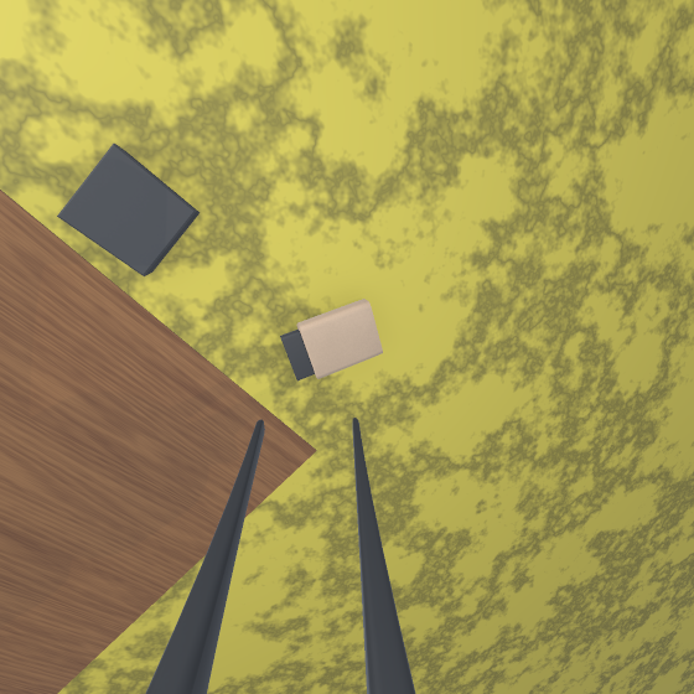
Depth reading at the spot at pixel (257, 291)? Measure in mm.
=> 171 mm
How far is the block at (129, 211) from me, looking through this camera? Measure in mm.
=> 132 mm
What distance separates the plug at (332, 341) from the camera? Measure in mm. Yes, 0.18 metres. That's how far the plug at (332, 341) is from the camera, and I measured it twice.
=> 180 mm
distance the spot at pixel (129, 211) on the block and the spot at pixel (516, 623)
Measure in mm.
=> 439 mm
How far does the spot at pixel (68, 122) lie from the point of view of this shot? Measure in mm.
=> 134 mm
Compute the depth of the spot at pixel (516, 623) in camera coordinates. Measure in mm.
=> 332 mm
